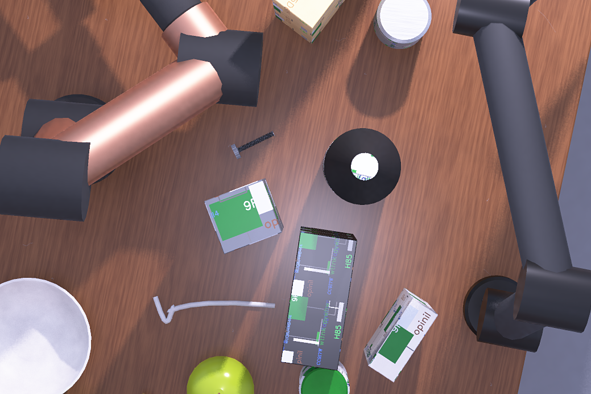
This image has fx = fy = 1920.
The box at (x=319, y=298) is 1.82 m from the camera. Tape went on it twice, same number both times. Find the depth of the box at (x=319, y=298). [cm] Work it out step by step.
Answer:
Depth = 182.0 cm (given)
So the depth is 182.0 cm.
